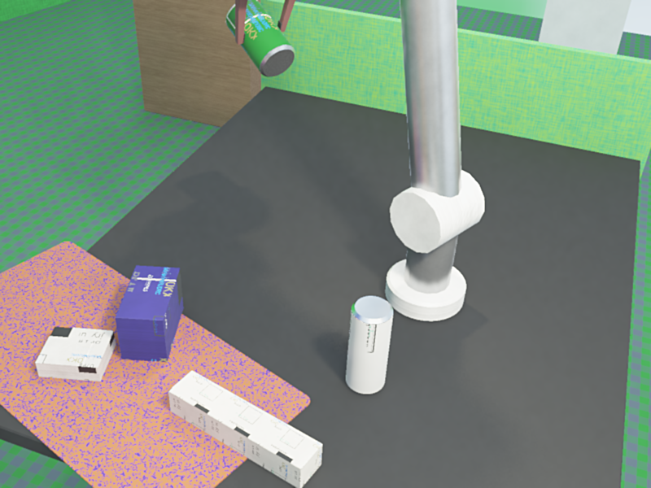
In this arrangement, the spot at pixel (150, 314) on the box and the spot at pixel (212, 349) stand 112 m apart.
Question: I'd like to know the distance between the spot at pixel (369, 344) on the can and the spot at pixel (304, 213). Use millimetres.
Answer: 458mm

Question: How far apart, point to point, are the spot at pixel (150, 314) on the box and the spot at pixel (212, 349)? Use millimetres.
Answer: That 112 m doesn't fit this picture. I'd estimate 112mm.

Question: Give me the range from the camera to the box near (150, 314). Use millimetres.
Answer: 1012mm

